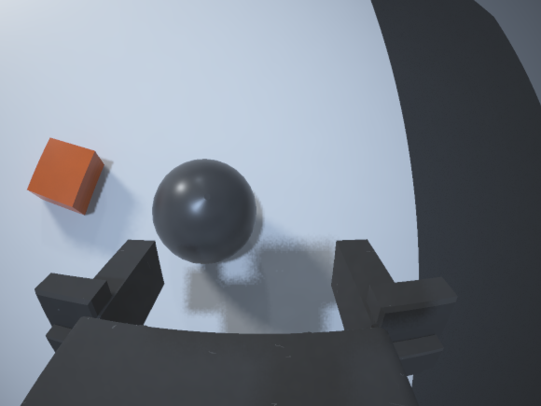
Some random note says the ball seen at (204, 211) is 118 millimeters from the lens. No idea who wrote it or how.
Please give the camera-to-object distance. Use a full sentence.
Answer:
The depth of the ball seen at (204, 211) is 144 millimeters.
